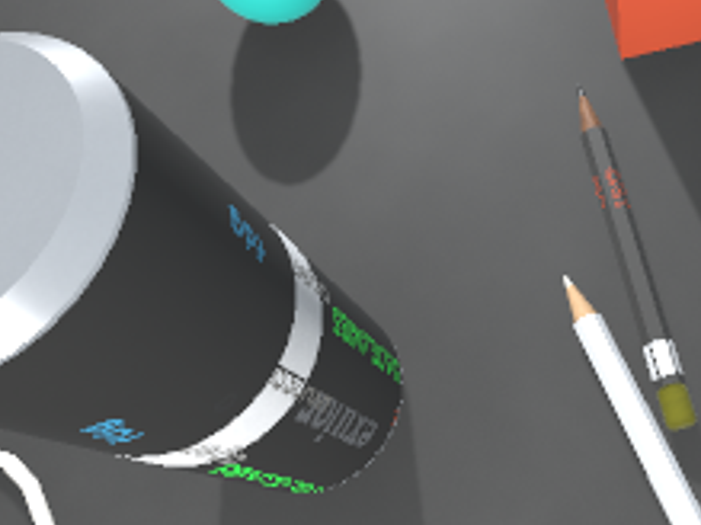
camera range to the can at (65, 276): 4.1 inches
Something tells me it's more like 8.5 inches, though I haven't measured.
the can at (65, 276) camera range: 4.1 inches
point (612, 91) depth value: 9.2 inches
